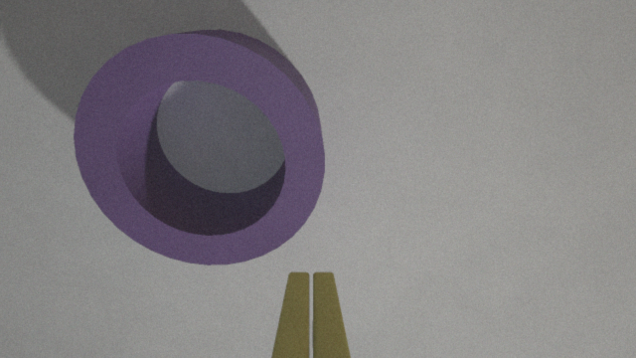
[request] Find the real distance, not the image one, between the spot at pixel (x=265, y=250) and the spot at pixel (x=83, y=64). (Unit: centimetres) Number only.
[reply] 13.8
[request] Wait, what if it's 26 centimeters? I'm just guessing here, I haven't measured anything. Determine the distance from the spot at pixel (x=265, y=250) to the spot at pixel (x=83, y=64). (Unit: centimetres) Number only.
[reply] 13.8
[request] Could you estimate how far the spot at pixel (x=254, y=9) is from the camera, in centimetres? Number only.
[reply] 18.5
